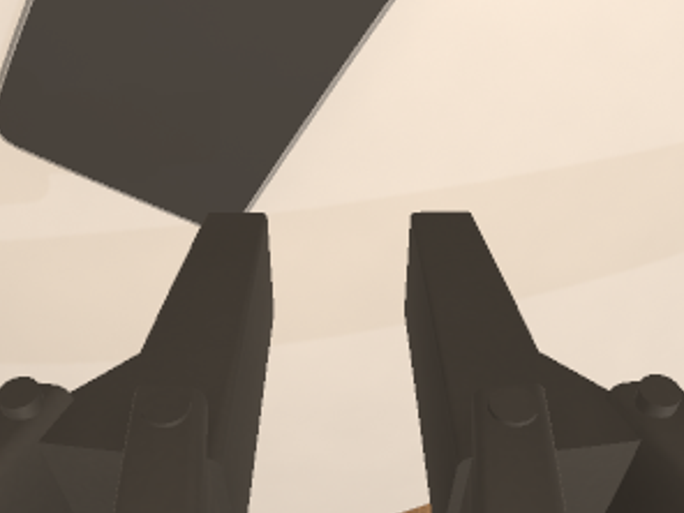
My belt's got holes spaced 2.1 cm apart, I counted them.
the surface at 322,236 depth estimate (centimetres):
18.5
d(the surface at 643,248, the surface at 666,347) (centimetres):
7.6
